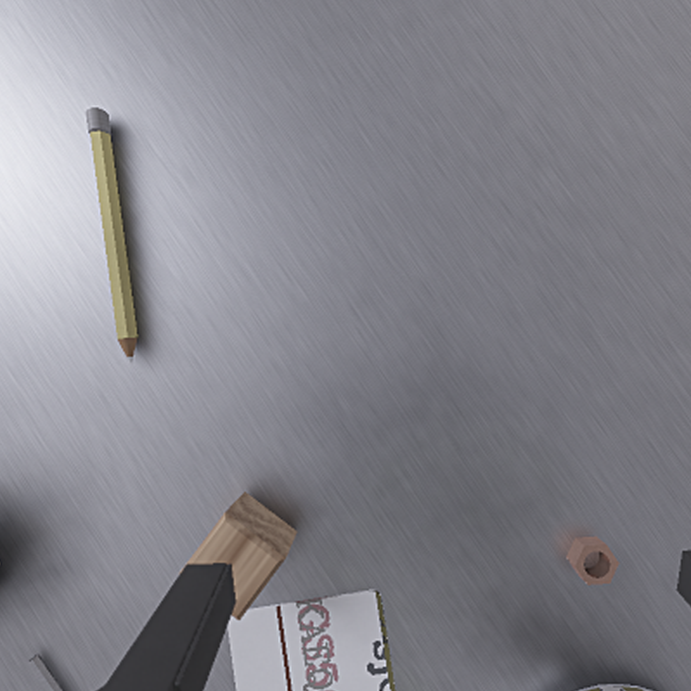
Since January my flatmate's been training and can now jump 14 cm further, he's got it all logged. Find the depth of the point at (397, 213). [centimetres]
15.5 cm.

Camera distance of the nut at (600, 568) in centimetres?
14.5 cm.

